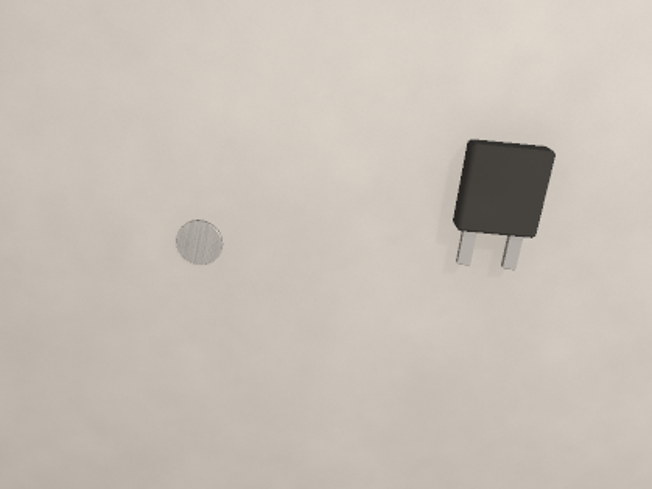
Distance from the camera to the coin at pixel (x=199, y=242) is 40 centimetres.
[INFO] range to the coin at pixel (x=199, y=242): 40 centimetres
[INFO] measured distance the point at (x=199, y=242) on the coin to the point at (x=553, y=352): 24.6 centimetres
